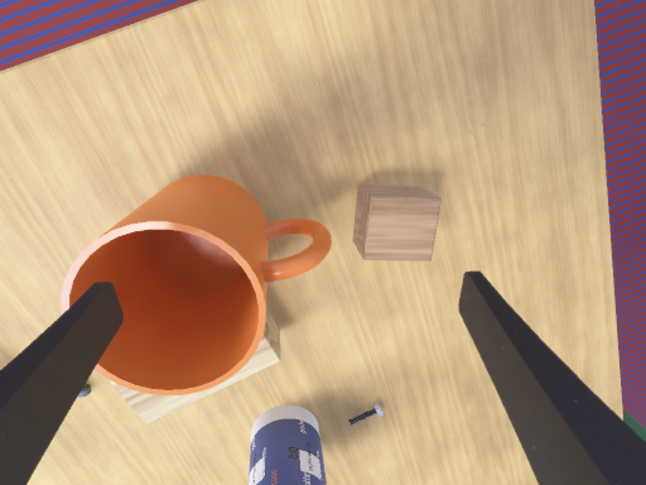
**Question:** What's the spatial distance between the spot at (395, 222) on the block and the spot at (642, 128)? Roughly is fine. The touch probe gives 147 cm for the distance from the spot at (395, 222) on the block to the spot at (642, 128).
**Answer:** 147 cm

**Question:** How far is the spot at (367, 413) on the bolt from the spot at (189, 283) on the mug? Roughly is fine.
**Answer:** 18 cm

